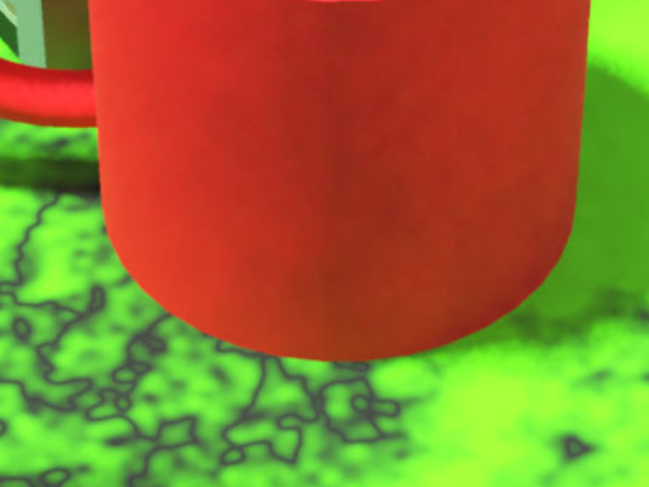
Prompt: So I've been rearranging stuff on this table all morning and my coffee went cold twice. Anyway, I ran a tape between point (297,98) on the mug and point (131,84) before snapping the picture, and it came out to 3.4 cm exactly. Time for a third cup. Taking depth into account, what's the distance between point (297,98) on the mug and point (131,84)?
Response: 3.4 cm.

